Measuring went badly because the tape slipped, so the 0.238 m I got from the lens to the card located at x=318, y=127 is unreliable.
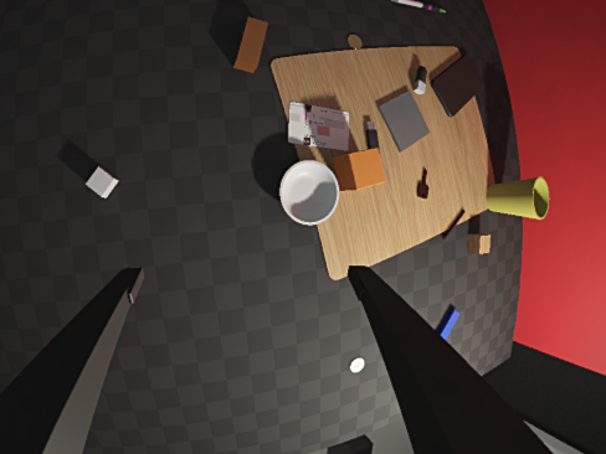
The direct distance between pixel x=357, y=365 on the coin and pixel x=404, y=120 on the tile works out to 0.37 m.
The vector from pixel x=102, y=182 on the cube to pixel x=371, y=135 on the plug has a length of 0.347 m.
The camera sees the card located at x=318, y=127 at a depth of 0.412 m.
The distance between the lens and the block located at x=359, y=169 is 0.388 m.
